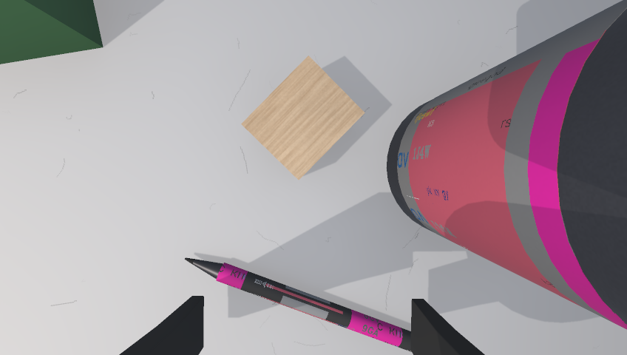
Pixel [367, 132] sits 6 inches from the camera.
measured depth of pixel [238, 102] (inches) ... 6
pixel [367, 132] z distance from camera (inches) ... 6
